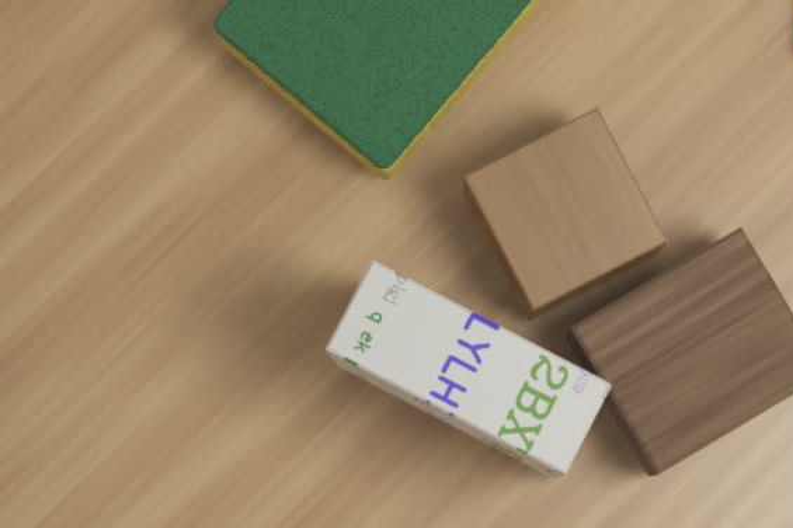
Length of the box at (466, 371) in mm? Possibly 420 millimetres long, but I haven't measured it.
roughly 74 millimetres
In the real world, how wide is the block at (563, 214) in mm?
roughly 46 millimetres
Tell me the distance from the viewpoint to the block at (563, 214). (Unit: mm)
roughly 766 millimetres
